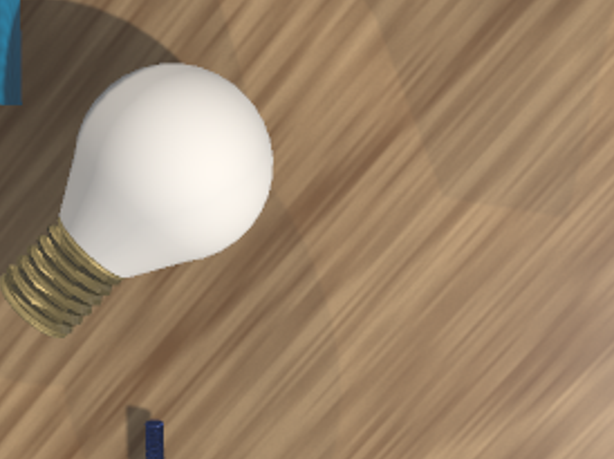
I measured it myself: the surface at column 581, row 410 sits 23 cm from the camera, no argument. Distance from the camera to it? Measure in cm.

23 cm.

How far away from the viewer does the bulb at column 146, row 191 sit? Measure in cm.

Approx. 18 cm.

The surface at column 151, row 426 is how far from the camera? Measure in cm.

Approx. 22 cm.

